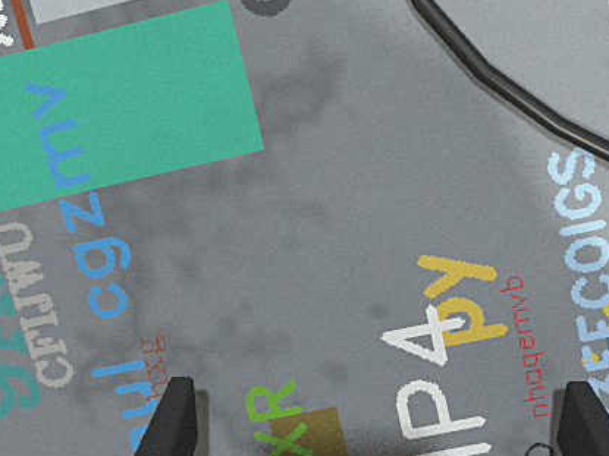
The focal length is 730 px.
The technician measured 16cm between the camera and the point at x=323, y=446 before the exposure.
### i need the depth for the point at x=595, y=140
about 13.9cm

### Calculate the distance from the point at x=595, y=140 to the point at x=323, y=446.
about 8.6cm

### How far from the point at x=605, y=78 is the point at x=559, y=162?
about 1.8cm

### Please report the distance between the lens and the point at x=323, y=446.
16cm

